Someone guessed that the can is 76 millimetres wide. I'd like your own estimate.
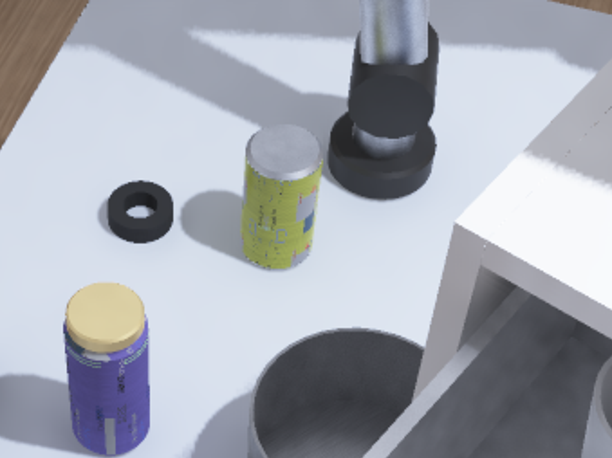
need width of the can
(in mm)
63 millimetres
